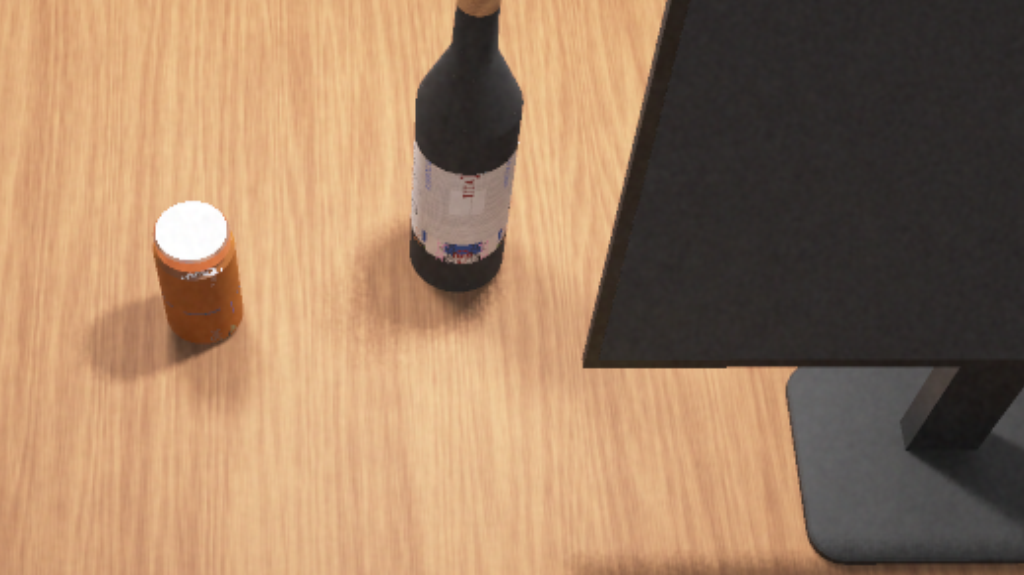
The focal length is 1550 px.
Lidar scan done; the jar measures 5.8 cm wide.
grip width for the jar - 5.8 cm
